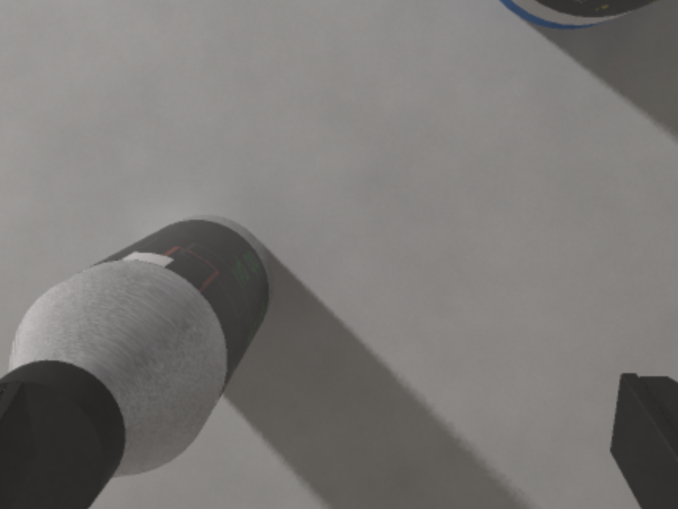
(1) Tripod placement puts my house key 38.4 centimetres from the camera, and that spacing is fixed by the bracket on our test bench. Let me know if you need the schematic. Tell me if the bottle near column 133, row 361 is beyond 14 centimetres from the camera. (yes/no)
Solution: Yes
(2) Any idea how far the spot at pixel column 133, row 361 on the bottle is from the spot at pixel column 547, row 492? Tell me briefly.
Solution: I get 19.8 centimetres.
